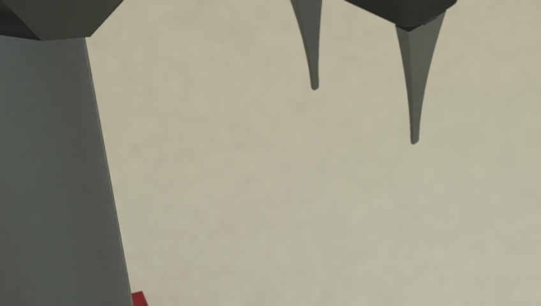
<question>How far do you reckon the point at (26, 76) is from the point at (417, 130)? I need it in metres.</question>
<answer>0.53 m</answer>
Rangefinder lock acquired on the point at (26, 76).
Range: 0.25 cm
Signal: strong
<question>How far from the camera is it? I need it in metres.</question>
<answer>About 0.248 m, going by the photo. Is 0.25 cm a typo?</answer>
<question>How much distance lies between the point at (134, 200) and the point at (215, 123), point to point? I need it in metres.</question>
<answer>0.129 m</answer>
